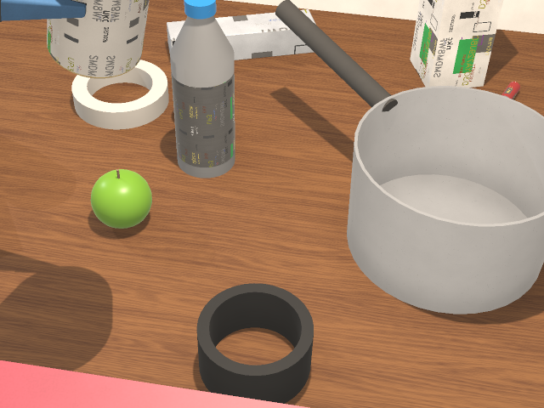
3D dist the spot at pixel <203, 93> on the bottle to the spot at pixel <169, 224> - 13.5 centimetres.
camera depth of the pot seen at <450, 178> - 89 centimetres.
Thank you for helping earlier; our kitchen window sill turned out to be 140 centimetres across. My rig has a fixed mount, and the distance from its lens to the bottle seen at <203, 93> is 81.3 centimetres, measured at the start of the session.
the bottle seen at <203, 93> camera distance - 81.3 centimetres.
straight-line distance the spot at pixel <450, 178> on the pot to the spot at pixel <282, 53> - 29.9 centimetres.
